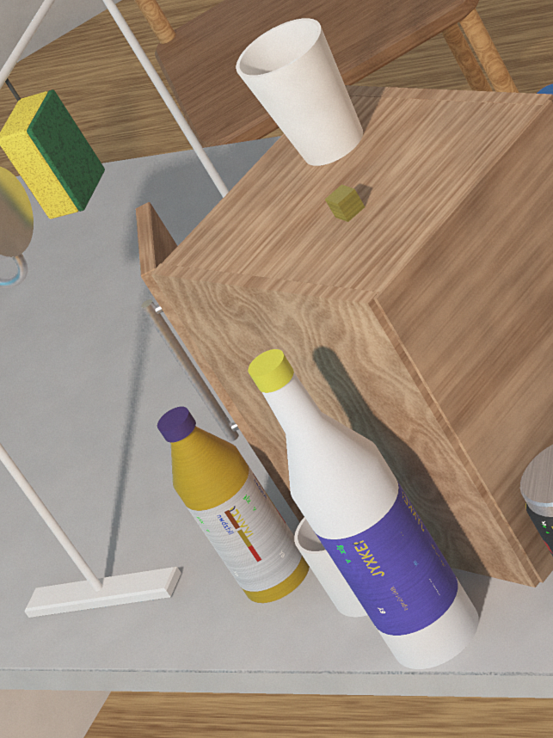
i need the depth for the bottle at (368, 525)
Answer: 1.96 m
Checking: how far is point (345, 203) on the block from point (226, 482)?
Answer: 0.28 m
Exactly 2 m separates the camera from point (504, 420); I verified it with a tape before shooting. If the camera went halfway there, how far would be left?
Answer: 1 m
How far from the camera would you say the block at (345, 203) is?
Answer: 1.99 m
